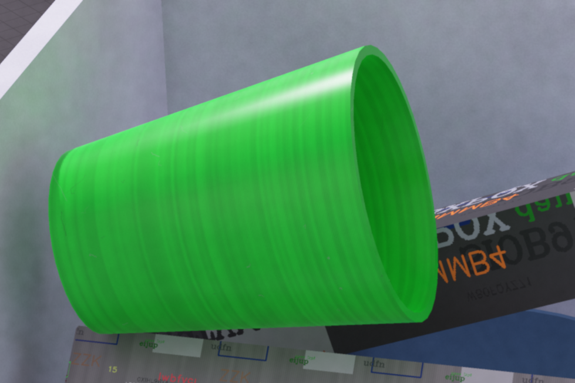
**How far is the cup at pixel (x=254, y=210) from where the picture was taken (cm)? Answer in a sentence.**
The cup at pixel (x=254, y=210) sits 63.6cm from the camera.

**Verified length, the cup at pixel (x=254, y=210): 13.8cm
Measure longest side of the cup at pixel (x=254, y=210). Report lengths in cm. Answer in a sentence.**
The longest visible dimension of the cup at pixel (x=254, y=210) is 13.8cm.

